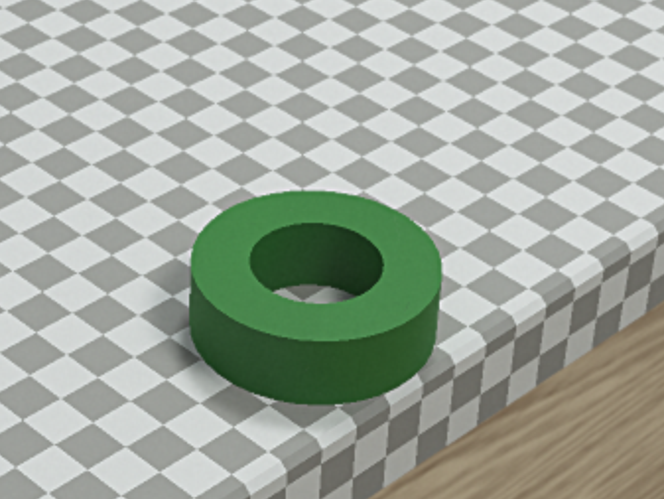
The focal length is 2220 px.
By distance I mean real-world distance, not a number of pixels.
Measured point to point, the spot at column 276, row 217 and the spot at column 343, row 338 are 49 mm apart.
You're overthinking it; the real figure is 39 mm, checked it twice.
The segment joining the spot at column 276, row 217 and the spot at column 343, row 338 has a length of 39 mm.
